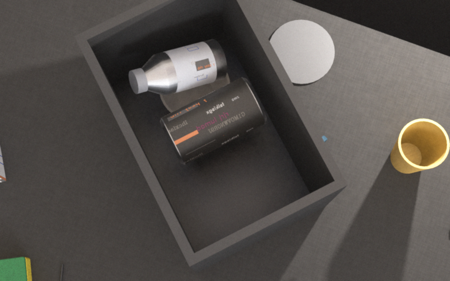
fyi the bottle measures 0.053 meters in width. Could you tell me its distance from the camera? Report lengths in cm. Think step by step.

Real size ≈ 5.3 cm (given)
Opposite edges: (172, 49), (183, 90)
Size in pixels = √((183 − 172)² + (90 − 49)²) = 42 px
Focal length ≈ 830 px
Distance from the camera = focal length × real size / size in pixels = 830 × 5.3 / 42 = 104.7 cm
